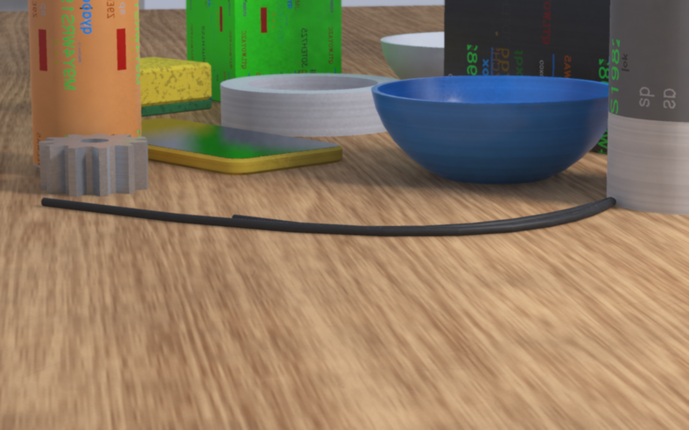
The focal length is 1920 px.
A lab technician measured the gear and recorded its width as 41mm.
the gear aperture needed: 41mm
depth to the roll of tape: 874mm
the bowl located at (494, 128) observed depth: 714mm
